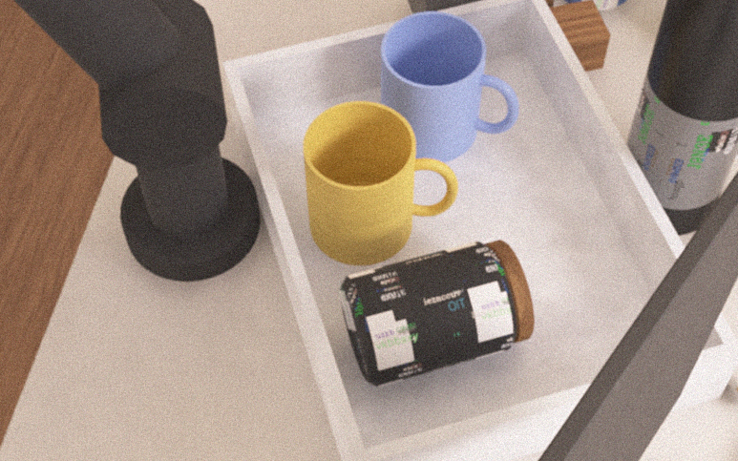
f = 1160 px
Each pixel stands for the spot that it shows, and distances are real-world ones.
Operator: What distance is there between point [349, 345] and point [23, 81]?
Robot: 1570 mm
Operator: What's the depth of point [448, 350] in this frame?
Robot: 879 mm
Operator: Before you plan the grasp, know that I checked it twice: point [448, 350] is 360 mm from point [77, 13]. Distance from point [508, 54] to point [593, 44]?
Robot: 84 mm
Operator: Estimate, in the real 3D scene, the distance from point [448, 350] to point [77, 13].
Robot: 360 mm
